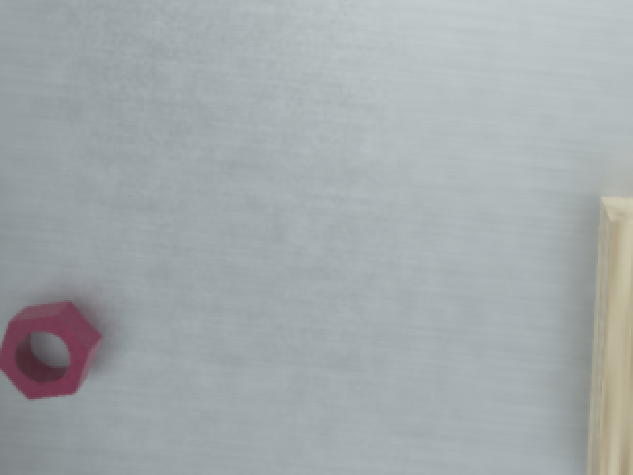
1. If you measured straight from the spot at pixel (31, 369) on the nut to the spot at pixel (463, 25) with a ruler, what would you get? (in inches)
Around 4.2 in, point to point.
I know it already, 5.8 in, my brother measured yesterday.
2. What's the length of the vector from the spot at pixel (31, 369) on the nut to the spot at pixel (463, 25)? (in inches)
Straight line: 5.8 in.
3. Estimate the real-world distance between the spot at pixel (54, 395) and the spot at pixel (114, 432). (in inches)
Straight line: 0.9 in.
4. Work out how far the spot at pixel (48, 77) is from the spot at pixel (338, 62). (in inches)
It comes to 3 in.
